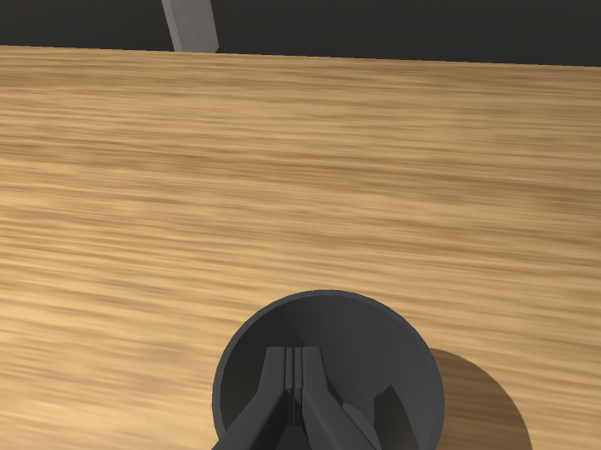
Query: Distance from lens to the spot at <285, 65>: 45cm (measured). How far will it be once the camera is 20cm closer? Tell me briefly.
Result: Going by the figure you gave, it's 25cm.
